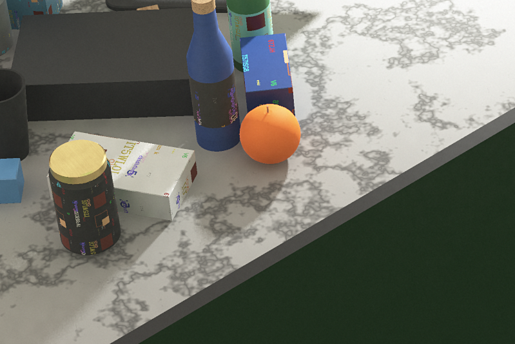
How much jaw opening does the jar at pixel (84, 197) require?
Approx. 8 cm.

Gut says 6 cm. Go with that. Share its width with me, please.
Approx. 8 cm.

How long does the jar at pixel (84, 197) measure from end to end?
Approx. 15 cm.

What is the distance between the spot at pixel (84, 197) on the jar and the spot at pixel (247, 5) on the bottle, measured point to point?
Approx. 41 cm.

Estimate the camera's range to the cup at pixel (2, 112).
Approx. 261 cm.

